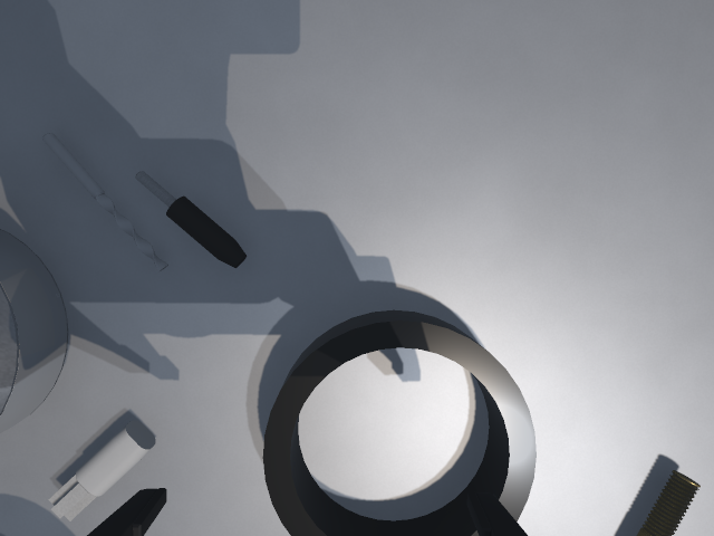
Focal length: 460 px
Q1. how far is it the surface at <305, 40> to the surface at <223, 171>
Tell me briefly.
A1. It's about 5.8 centimetres.

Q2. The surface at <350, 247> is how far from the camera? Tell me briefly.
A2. Approximately 17.9 centimetres.

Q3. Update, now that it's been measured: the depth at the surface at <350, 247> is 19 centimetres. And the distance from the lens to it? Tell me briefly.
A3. Based on your figure, 19 centimetres.

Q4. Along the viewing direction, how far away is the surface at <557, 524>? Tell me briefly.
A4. It's 19.8 centimetres away.

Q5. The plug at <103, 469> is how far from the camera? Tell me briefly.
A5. That's 18.1 centimetres.

